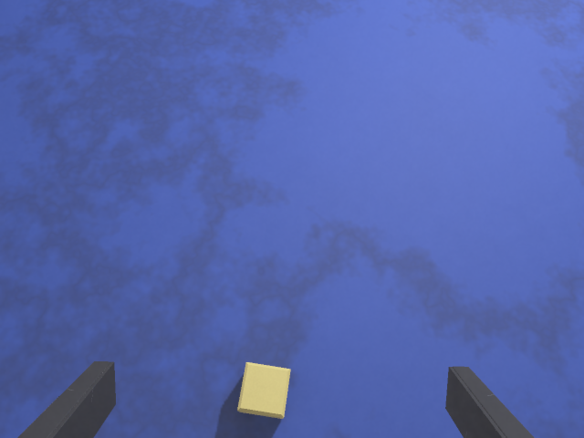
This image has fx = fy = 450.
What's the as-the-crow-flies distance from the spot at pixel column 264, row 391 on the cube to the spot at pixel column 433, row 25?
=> It's about 28.2 cm.
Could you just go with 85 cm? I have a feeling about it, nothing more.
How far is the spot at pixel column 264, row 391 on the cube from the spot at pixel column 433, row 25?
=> It's about 28.2 cm.
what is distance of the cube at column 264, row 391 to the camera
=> That's 20.1 cm.
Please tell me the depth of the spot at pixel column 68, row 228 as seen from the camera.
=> Roughly 25.2 cm from the viewpoint.
